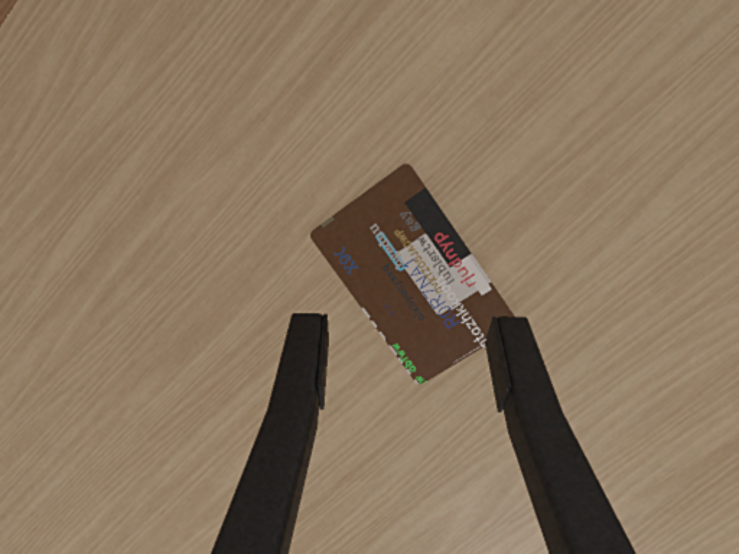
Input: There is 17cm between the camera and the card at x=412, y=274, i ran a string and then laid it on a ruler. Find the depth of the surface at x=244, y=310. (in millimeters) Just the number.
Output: 181
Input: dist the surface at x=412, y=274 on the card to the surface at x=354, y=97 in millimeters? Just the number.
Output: 60
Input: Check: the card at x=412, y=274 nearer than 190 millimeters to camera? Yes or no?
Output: Yes
